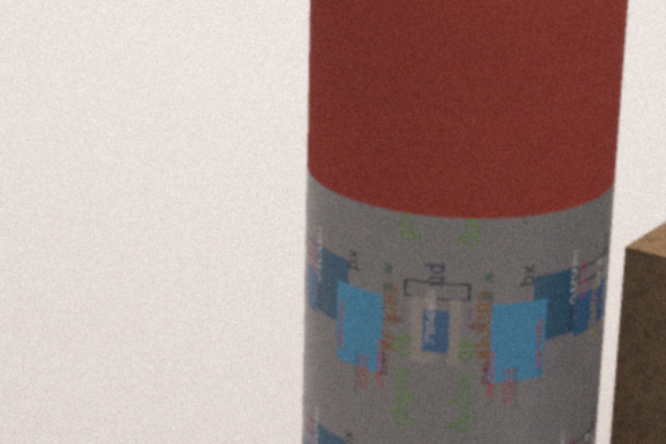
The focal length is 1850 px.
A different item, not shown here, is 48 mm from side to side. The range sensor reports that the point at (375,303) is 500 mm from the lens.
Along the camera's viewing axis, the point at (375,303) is 500 mm out.
